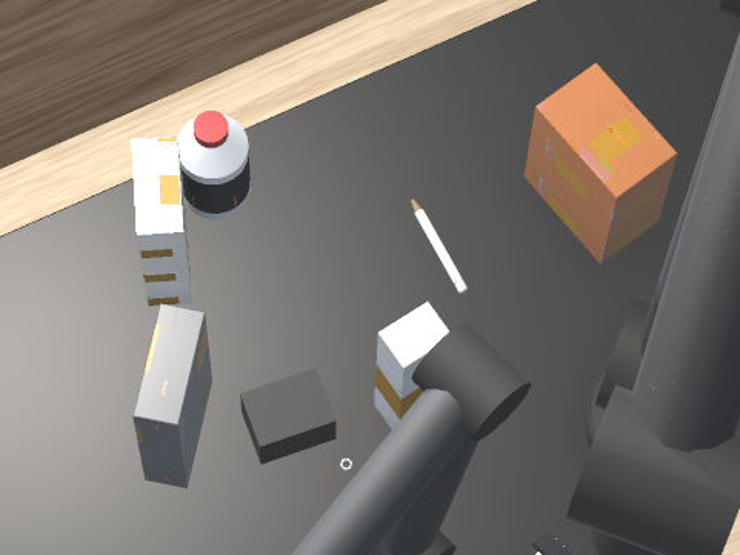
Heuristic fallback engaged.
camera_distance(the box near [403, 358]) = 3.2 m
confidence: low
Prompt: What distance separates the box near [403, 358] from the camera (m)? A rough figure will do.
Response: Its depth is about 2.4 m.

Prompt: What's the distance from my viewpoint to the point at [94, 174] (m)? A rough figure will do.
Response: 3.3 m from the camera.

